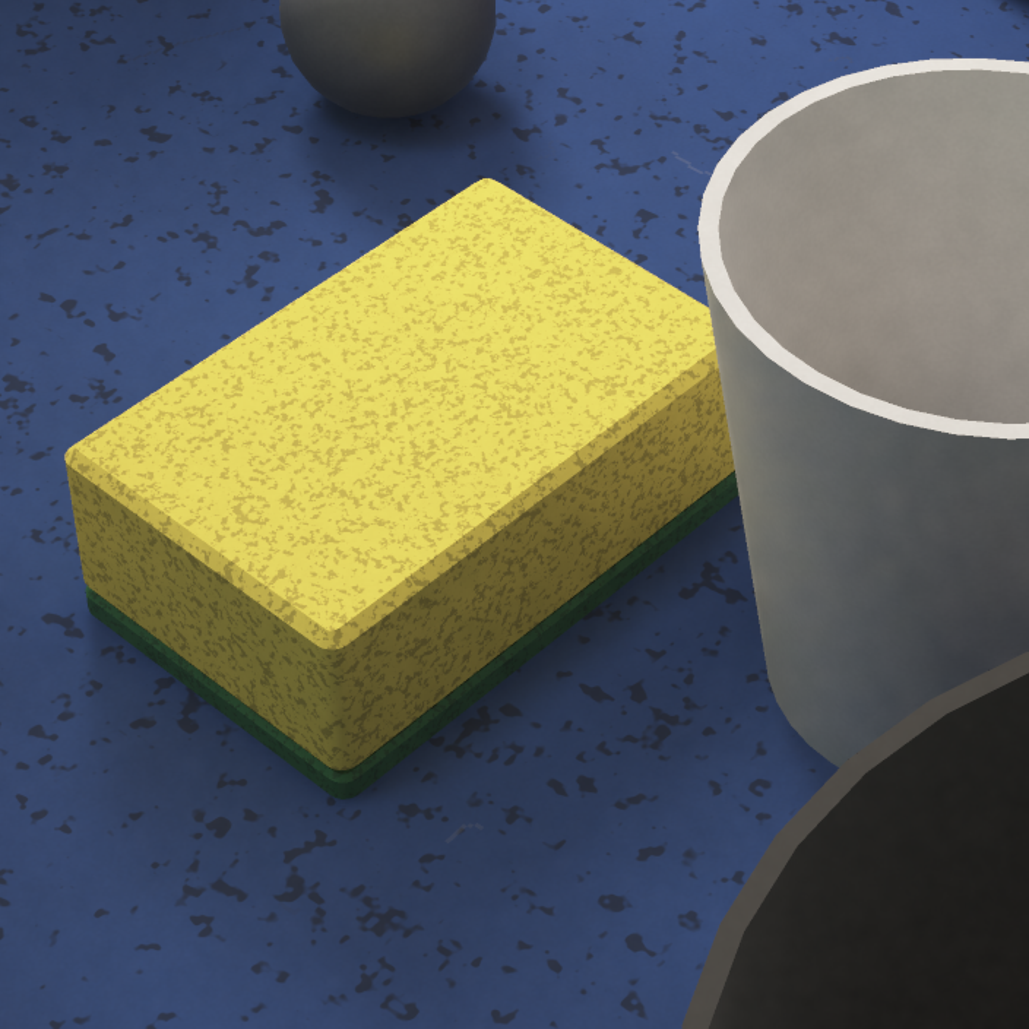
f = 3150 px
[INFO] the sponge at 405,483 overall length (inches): 4.1
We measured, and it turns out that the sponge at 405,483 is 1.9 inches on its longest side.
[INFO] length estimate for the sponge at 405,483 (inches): 1.9
